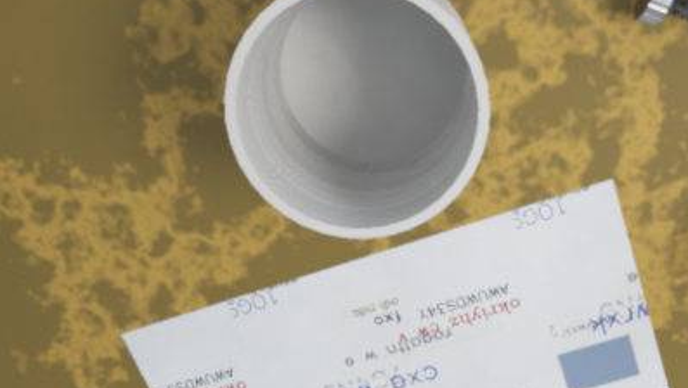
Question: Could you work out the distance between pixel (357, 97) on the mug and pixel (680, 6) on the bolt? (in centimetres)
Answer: 11.7 centimeters

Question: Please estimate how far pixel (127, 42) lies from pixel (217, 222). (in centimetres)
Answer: 7.5 centimeters

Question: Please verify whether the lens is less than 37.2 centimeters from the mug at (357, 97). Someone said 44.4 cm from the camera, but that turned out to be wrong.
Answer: yep

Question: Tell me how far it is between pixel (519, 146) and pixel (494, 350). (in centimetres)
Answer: 8.8 centimeters

